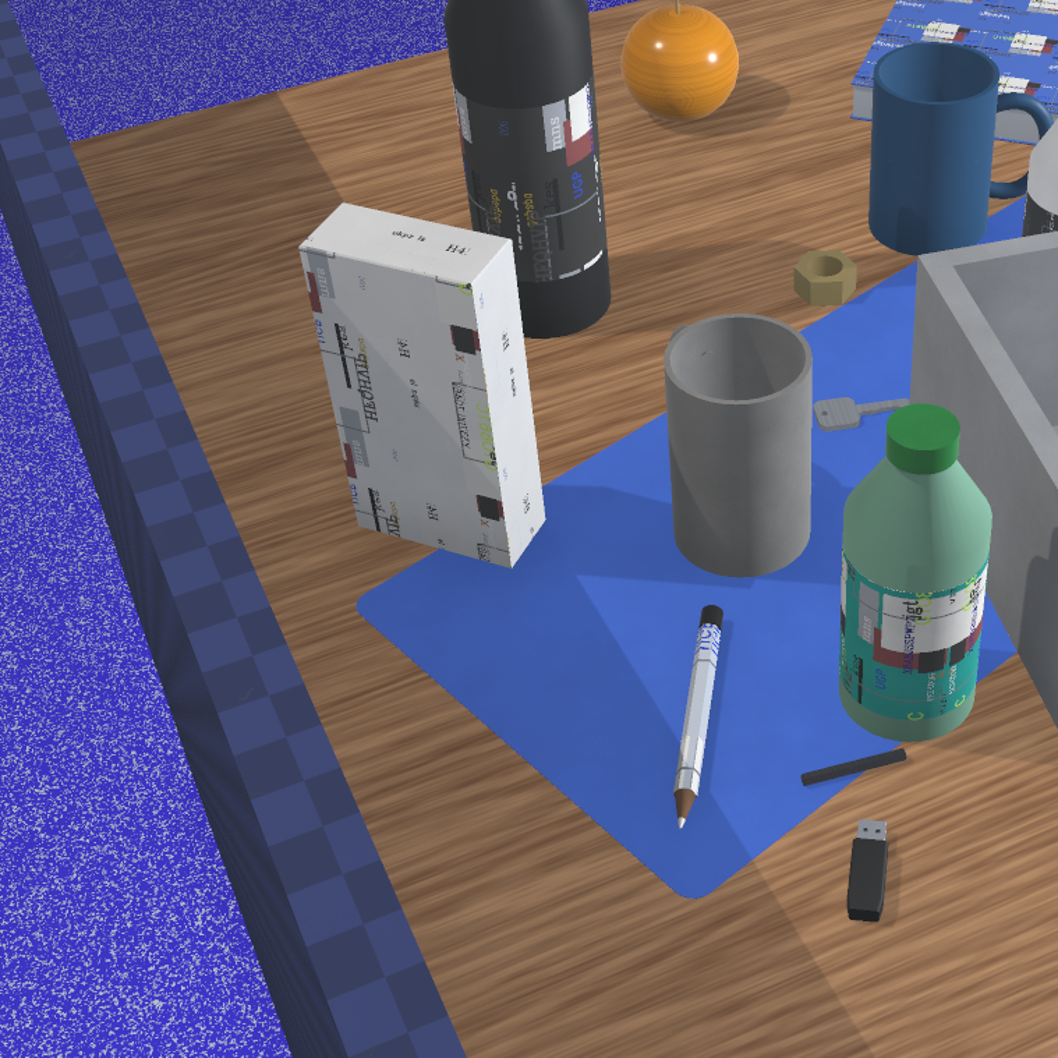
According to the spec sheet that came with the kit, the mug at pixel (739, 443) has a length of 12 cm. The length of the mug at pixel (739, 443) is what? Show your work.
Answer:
Physical size = 12.0 cm, as given
There's nothing to calculate: the length is 12.0 cm.
